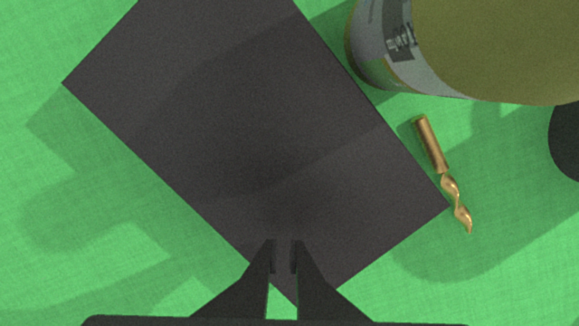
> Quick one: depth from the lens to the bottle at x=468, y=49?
Approx. 6 centimetres
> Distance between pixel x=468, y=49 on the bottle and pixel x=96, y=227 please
Approx. 19.6 centimetres
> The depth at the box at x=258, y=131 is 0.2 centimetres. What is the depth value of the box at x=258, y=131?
About 12.6 centimetres, going by the photo. Is 0.2 centimetres a typo?
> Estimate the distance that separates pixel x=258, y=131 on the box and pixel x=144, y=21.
Approx. 6 centimetres
